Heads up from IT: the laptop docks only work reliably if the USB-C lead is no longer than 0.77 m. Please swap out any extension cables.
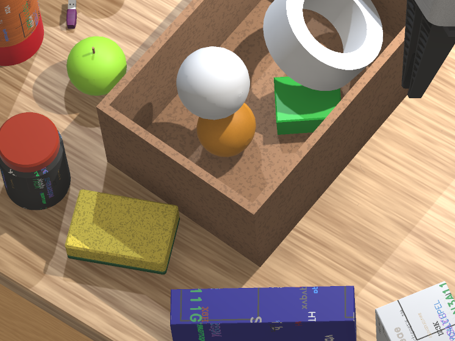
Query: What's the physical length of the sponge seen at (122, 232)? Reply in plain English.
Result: It measures roughly 0.11 m.
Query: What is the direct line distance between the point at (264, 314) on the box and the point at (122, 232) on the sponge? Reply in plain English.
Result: 0.2 m
